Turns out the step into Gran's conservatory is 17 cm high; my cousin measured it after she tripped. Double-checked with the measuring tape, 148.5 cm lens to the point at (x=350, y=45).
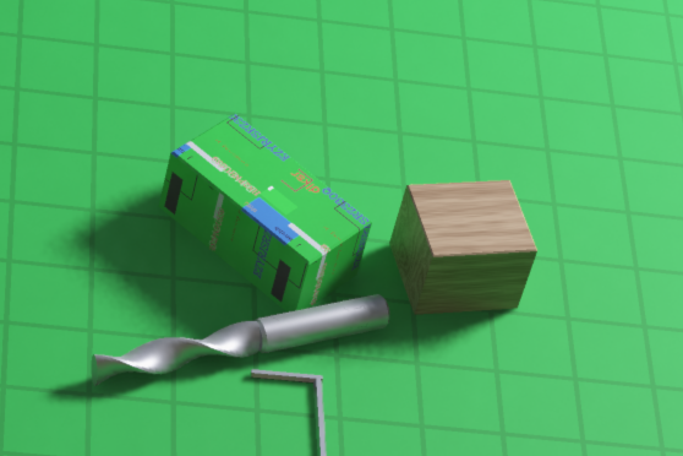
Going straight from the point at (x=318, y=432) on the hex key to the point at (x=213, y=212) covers 11.4 cm.
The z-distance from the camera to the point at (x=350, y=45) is 148.5 cm.
